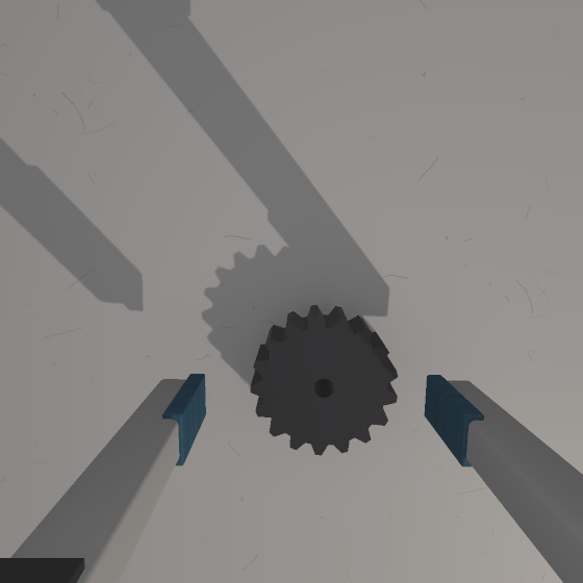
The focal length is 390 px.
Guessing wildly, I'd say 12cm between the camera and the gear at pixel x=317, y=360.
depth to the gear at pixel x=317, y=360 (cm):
13.7
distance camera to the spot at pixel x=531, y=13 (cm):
13.3
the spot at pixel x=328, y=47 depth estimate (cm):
13.6
